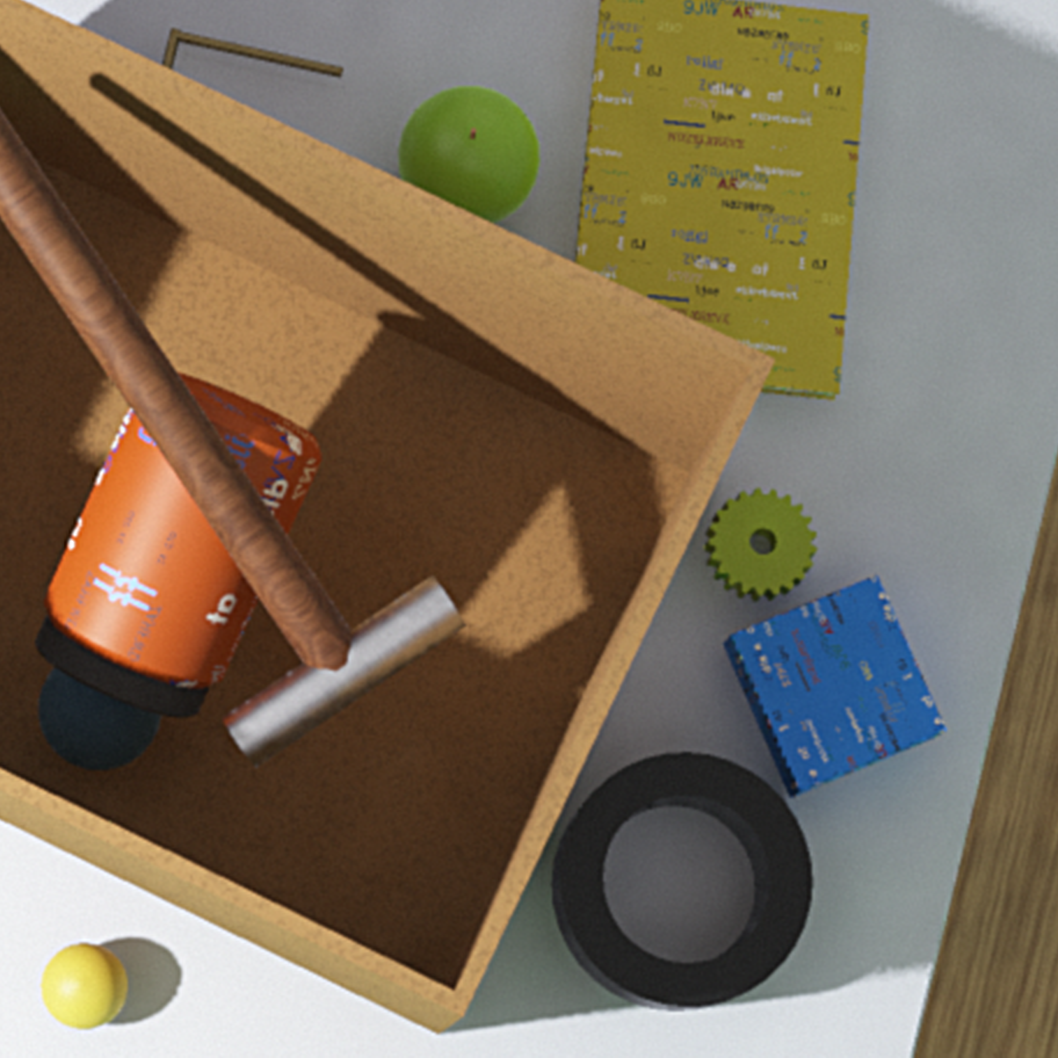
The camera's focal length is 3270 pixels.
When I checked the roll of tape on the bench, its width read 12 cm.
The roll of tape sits 152 cm from the camera.
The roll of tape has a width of 12 cm.
